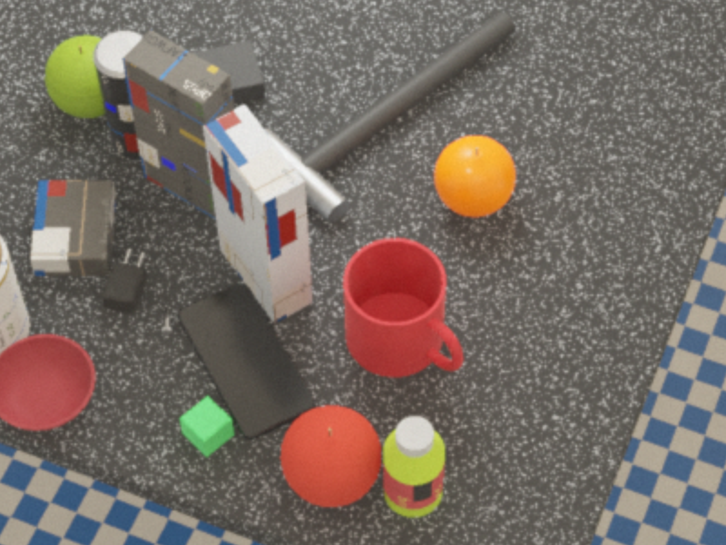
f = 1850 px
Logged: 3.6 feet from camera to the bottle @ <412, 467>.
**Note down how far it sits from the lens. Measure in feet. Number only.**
3.6

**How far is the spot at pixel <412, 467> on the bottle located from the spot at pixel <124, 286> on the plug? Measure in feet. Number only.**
0.8

